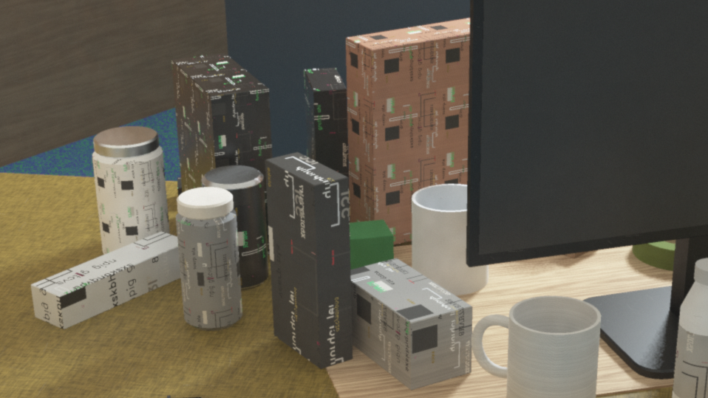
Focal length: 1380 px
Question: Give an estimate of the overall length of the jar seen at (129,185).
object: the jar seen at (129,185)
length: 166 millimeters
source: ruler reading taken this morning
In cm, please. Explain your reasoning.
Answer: Physical size = 16.6 cm, as given
Answer: 16.6 cm
